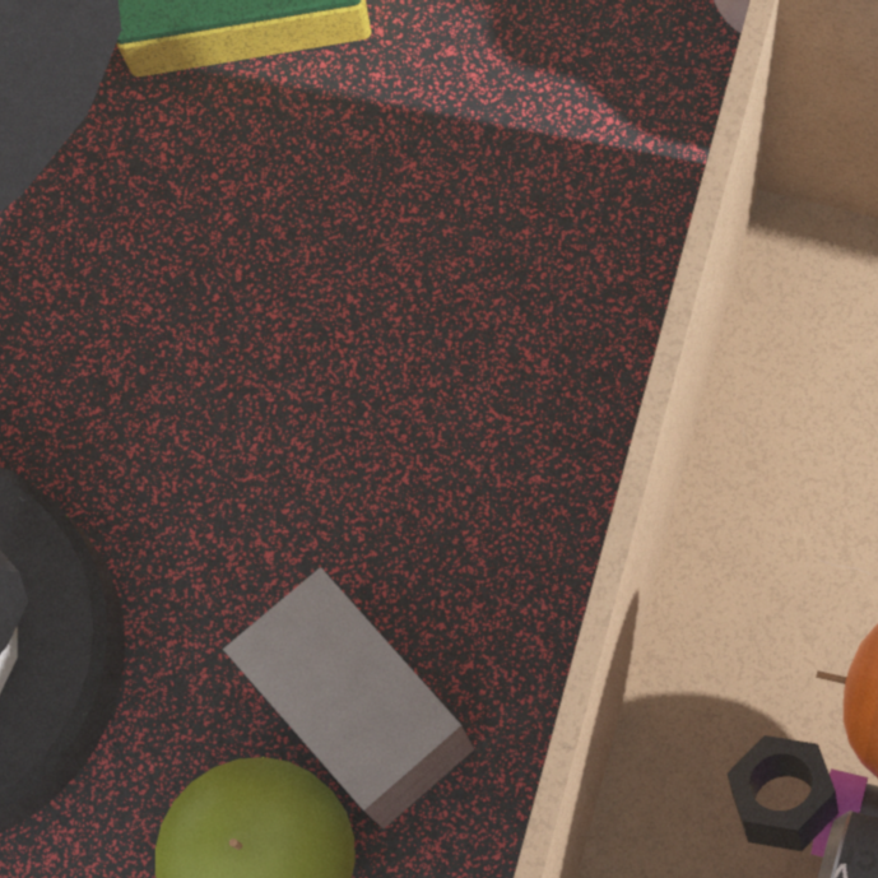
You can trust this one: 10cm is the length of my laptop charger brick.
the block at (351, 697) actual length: 9cm
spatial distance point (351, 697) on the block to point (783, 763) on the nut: 15cm
